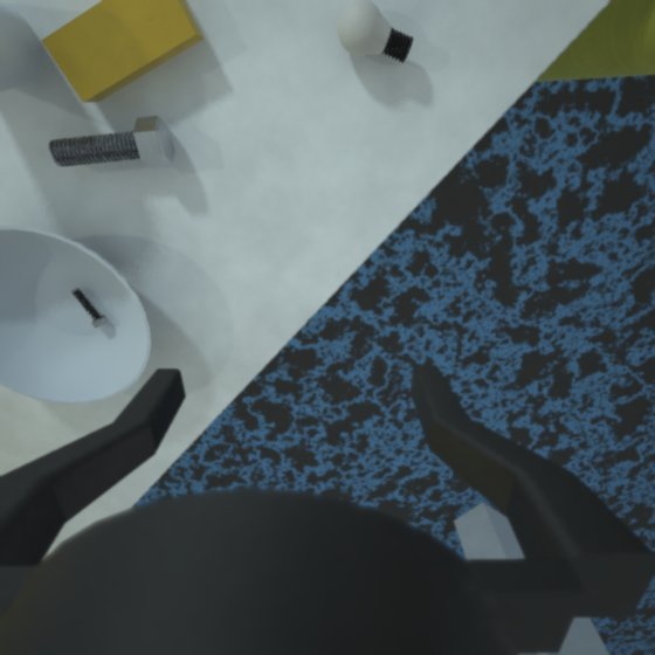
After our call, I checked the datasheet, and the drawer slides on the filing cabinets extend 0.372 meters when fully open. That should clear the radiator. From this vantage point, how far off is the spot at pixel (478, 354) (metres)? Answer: Its depth is about 1.304 meters.
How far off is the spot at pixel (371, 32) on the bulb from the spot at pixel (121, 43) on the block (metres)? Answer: Straight line: 0.167 meters.
